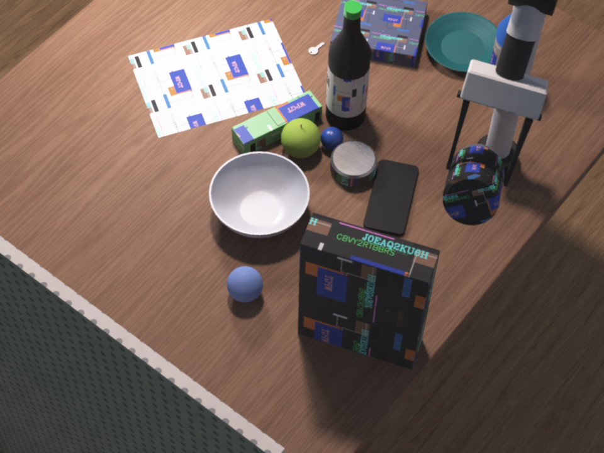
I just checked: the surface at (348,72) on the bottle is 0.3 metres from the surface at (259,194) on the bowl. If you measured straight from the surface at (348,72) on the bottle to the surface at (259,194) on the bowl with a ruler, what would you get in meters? 0.3 metres
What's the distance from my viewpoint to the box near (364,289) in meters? 2.17 metres
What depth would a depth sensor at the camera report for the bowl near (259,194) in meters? 2.55 metres
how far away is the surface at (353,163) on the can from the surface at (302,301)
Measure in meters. 0.39 metres
